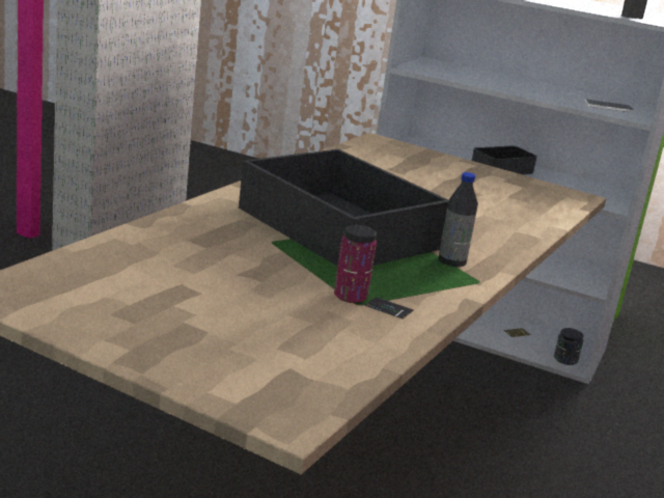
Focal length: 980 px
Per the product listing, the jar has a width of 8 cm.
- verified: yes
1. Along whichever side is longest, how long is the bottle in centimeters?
26 cm
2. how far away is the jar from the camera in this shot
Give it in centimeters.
228 cm
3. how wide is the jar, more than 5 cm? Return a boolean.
true
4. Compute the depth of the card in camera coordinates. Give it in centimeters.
233 cm
